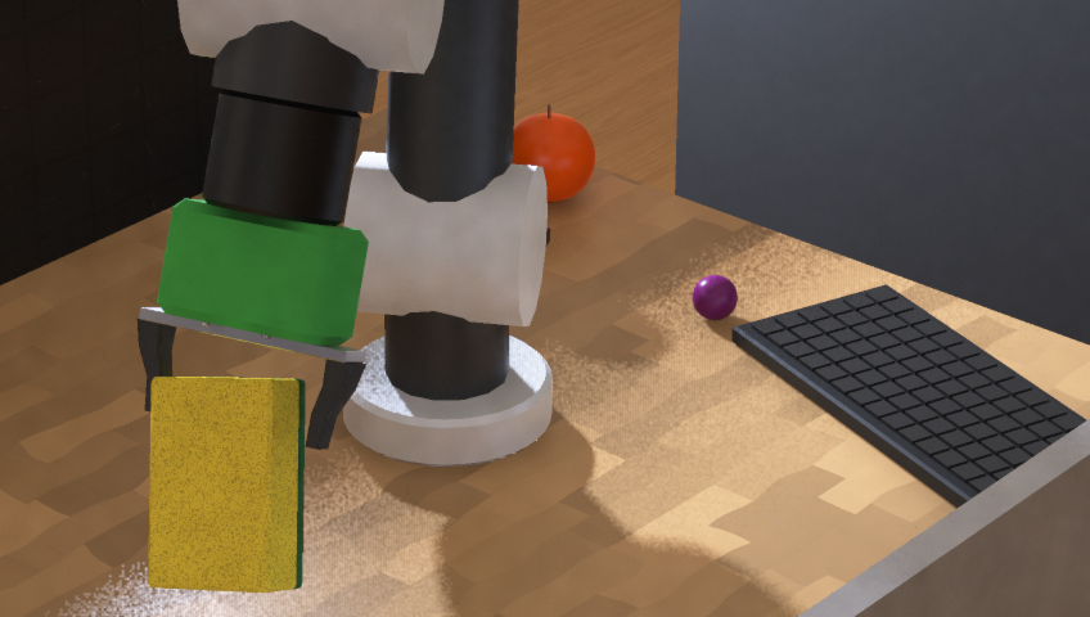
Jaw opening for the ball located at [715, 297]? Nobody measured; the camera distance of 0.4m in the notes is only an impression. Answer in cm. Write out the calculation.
Depth ≈ 250.7 cm
Edge pixels: (693, 297), (737, 297)
Apparent size = 737 - 693 = 44 px
Focal length ≈ 3630 px
Actual size = depth · apparent size / focal length = 250.7 · 44 / 3630 = 3.0 cm
